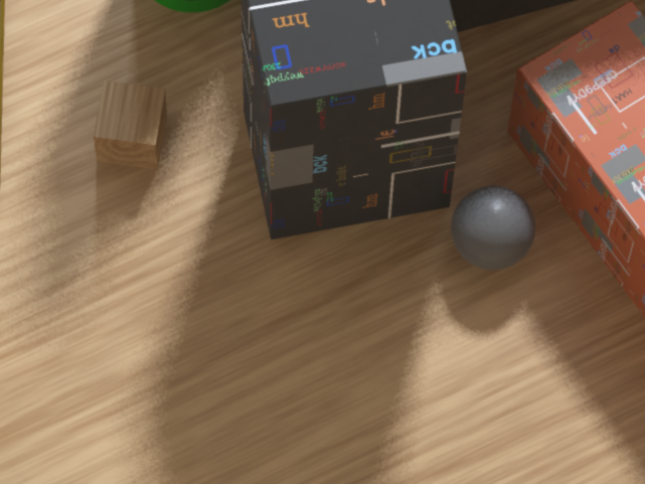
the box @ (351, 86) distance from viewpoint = 156 cm
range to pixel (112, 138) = 169 cm
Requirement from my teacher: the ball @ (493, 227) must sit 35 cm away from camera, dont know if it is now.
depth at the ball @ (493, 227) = 167 cm
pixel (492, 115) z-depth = 174 cm
